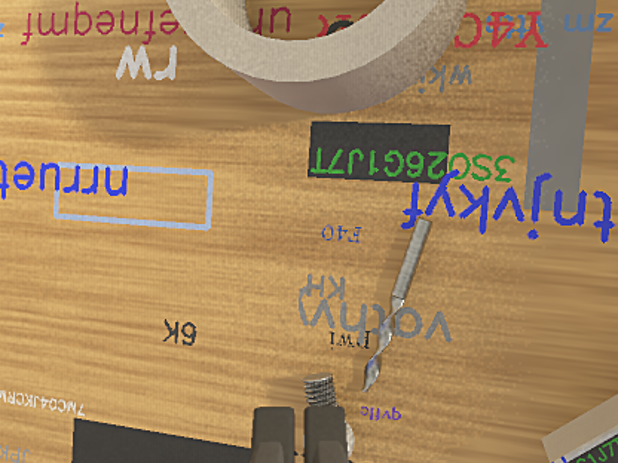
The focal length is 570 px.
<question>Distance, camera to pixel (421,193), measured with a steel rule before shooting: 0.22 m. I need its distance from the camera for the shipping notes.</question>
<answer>That's 0.22 m.</answer>
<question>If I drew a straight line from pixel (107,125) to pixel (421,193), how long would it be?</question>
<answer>0.14 m</answer>
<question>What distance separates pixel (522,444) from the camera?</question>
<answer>It's 0.21 m away.</answer>
